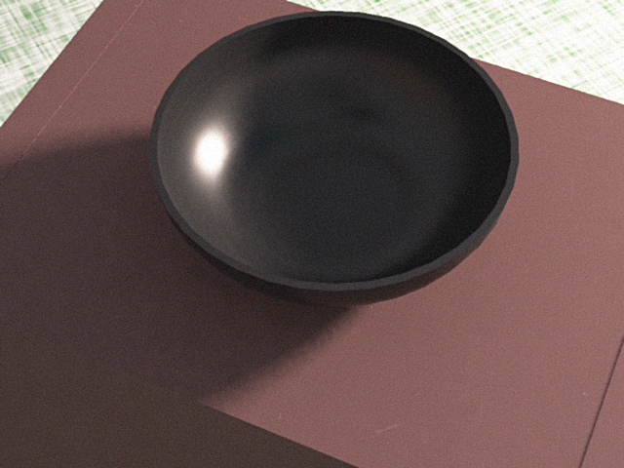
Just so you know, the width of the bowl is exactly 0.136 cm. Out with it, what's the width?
That 0.136 cm doesn't fit this picture. I'd estimate 0.136 m.
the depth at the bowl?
0.486 m
